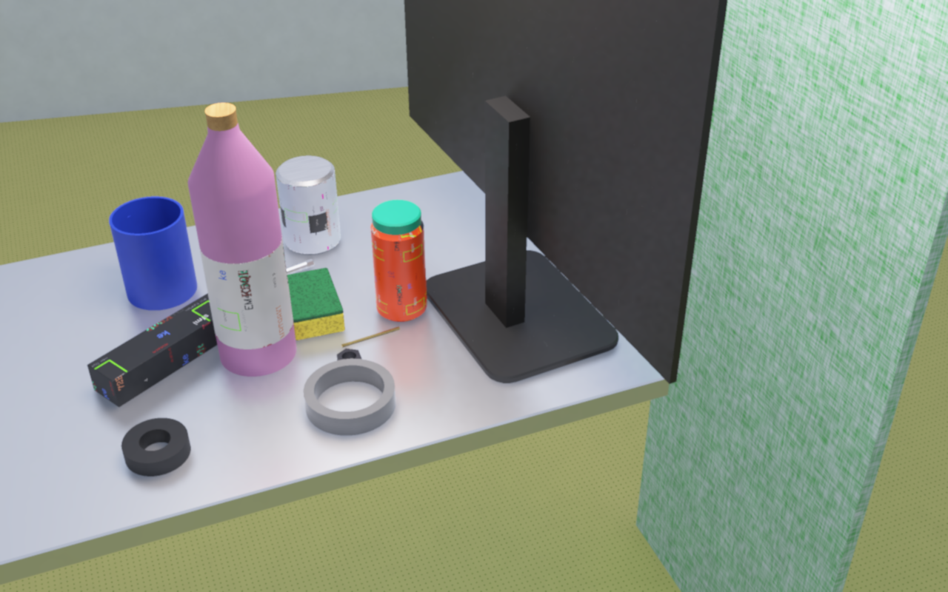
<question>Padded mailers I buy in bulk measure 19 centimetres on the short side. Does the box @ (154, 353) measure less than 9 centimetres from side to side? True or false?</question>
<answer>True.</answer>
